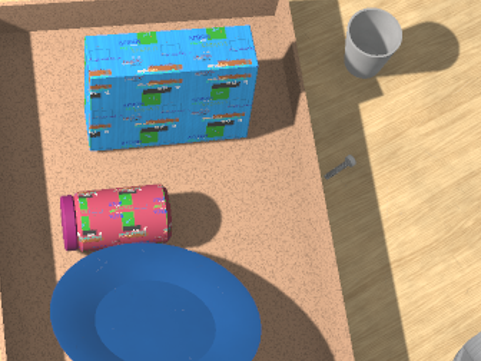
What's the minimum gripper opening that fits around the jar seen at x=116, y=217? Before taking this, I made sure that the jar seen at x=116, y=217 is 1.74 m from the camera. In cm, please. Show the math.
Depth = 174.0 cm (your figure)
Edges: (113, 188), (118, 243)
Size in the image = √((118 - 113)² + (243 - 188)²) = 55 px
Focal length ≈ 1450 px
Physical size = depth × size in the image / focal length = 174.0 × 55 / 1450 = 6.6 cm
